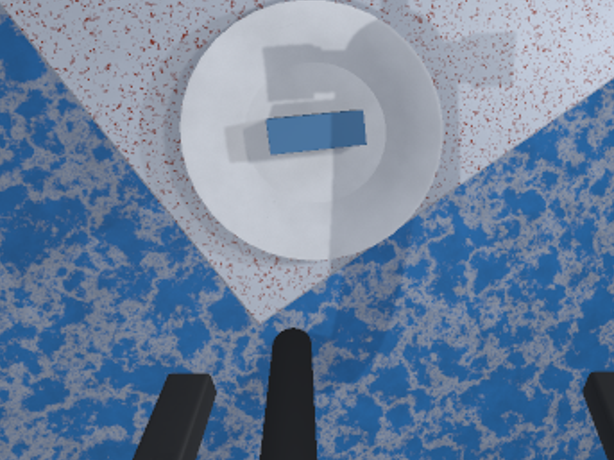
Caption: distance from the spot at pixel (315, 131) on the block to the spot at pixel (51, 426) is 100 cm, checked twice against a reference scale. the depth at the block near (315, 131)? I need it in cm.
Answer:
28.2 centimeters
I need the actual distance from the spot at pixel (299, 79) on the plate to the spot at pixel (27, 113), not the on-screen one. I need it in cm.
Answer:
76.8 centimeters
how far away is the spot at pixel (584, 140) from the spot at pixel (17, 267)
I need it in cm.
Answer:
113.6 centimeters
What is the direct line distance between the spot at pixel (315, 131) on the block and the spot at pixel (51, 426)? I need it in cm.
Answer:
100 centimeters
